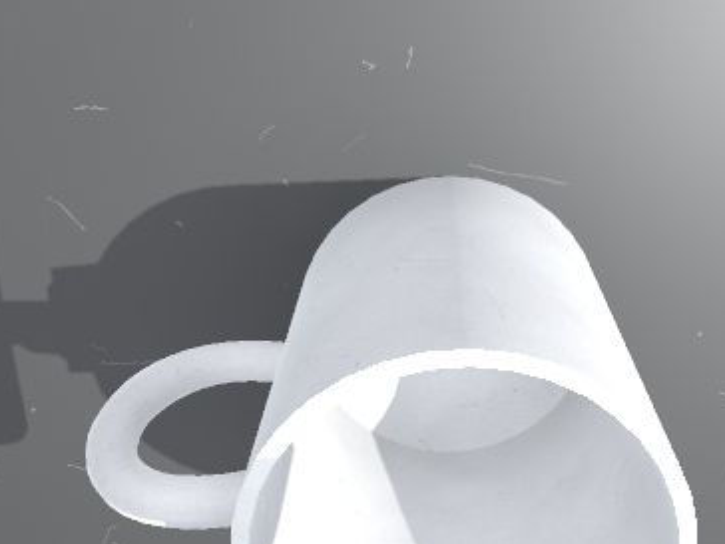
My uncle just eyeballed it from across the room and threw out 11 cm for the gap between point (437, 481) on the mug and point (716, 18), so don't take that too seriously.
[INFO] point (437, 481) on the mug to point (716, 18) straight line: 13 cm.
